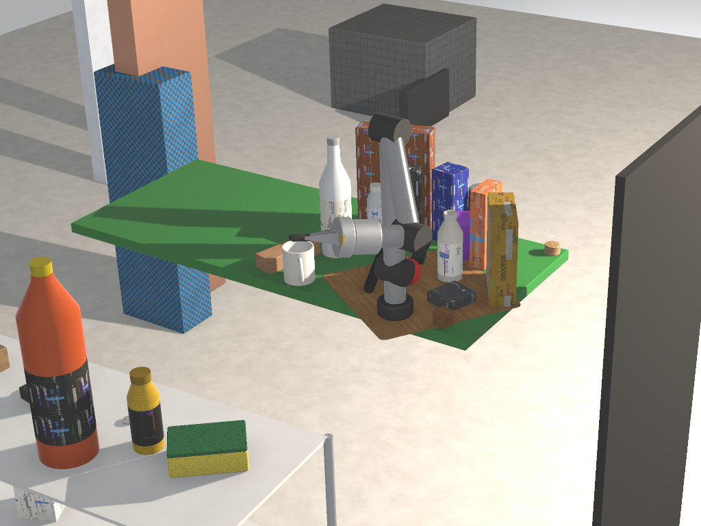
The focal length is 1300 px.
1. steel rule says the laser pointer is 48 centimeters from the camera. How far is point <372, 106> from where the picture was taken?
617 centimeters
